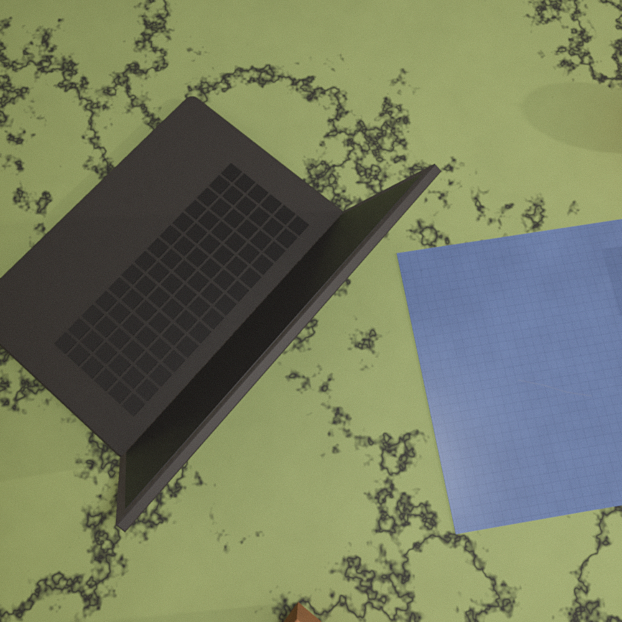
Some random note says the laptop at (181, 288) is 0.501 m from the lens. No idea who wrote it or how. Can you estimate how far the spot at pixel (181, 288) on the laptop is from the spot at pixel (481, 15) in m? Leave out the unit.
0.481
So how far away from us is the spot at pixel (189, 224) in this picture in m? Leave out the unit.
0.655
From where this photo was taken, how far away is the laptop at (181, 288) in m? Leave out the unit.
0.637
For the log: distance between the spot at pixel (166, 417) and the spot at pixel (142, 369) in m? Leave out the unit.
0.079
